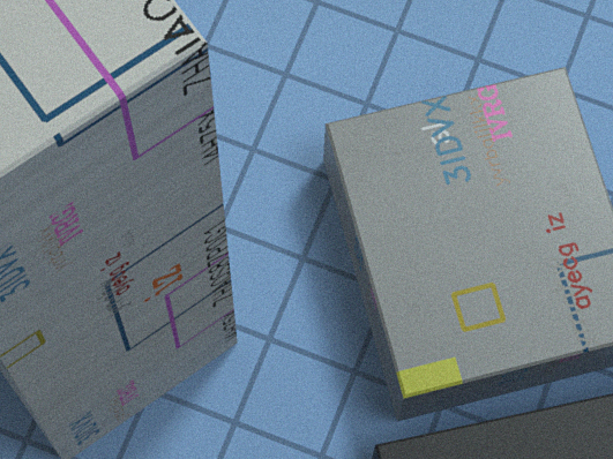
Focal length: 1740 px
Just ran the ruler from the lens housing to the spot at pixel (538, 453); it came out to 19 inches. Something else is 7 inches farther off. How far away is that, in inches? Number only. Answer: 26
